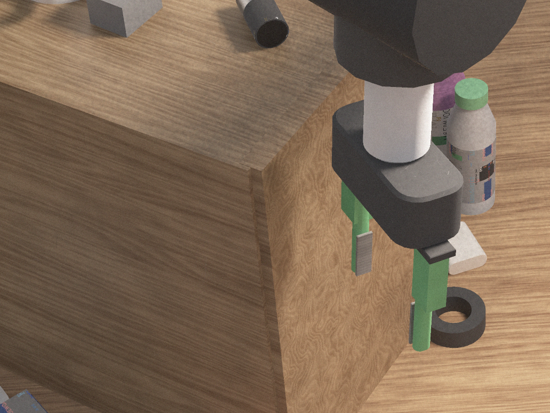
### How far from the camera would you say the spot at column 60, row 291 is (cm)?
Close to 141 cm.

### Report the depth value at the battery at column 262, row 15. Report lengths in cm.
Maybe 127 cm.

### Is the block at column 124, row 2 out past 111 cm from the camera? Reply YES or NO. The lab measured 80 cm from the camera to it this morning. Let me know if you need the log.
NO.

